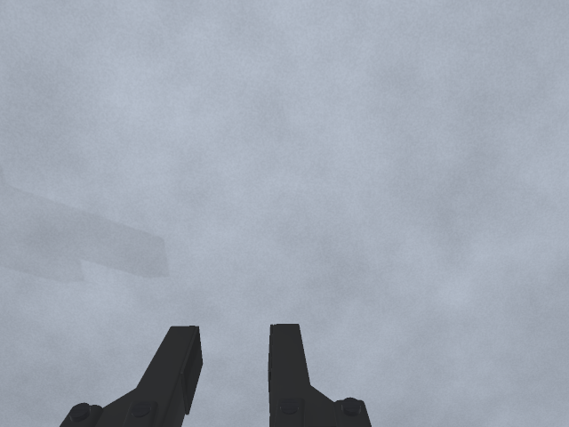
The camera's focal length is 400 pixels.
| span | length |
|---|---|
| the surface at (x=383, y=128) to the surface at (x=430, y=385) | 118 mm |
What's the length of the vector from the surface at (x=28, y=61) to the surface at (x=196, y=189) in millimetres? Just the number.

70

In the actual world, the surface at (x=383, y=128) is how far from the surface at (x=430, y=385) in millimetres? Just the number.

118

